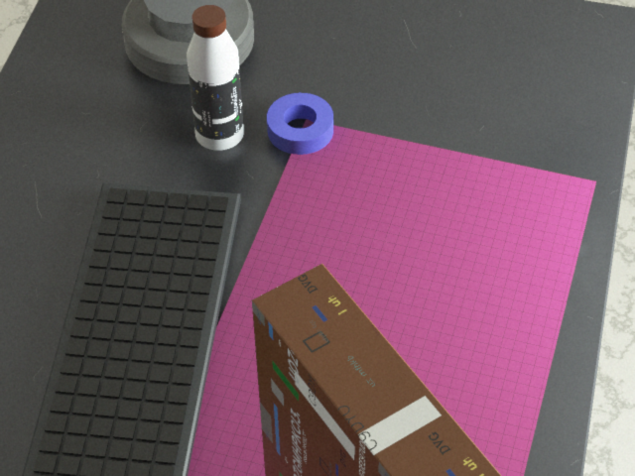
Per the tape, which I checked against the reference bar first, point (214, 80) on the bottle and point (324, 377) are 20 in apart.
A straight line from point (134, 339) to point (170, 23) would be 14 in long.
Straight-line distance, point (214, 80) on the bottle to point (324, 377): 20 in.
